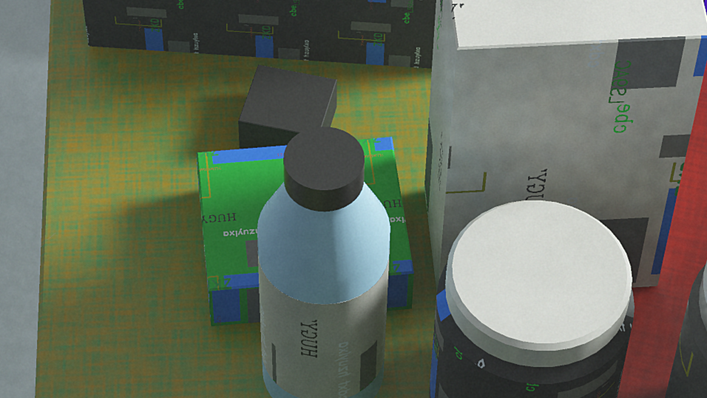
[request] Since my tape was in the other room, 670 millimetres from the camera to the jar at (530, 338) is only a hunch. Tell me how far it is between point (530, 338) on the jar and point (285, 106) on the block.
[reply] I get 215 millimetres.
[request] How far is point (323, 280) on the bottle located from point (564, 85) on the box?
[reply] ~118 millimetres
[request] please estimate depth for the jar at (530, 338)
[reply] Estimated at 792 millimetres.
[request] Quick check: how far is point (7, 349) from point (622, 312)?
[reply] Just about 958 millimetres.
